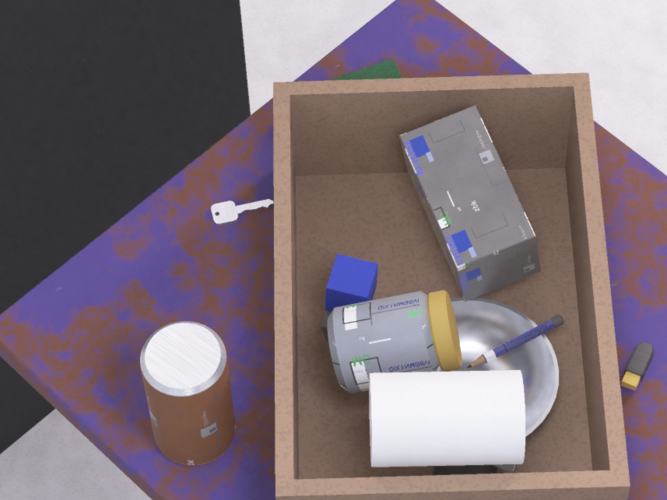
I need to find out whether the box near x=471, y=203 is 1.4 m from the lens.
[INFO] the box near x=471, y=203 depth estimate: 1.8 m
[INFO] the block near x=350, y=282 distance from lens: 1.8 m
